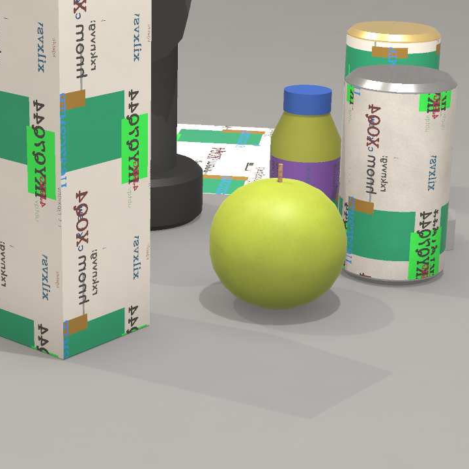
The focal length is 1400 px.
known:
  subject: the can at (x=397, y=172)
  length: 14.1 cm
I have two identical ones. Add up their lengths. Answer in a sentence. It works out to 28.2 cm.
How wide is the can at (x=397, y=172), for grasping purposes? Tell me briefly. 6.9 cm
